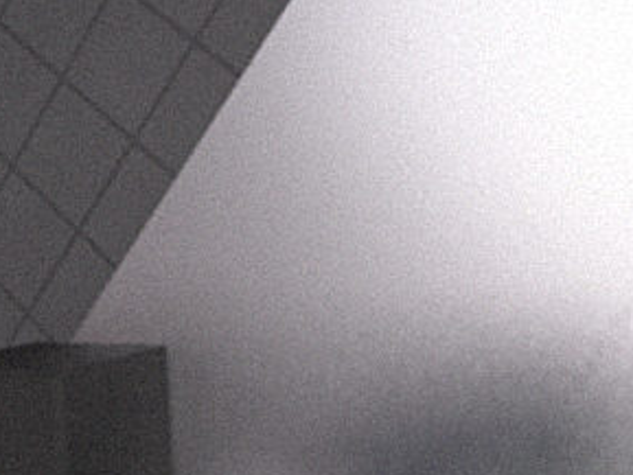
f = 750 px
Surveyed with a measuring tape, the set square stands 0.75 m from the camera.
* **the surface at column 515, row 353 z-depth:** 0.136 m
